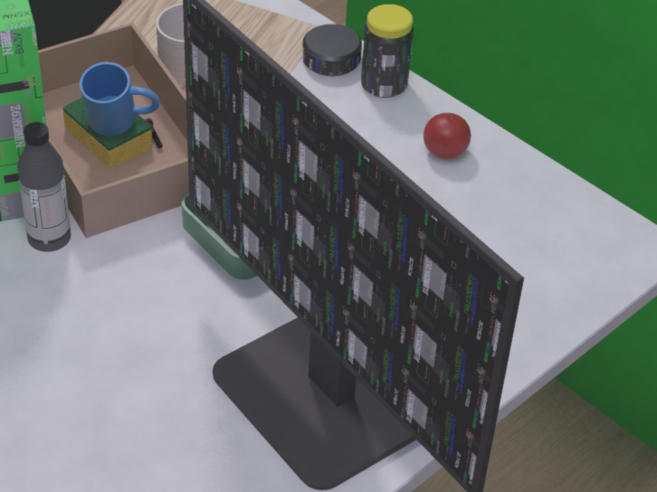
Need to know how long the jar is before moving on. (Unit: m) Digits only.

0.13

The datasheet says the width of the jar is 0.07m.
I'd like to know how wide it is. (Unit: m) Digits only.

0.07

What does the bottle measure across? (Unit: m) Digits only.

0.06

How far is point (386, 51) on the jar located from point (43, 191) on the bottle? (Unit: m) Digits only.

0.57

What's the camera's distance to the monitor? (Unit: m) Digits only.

1.66

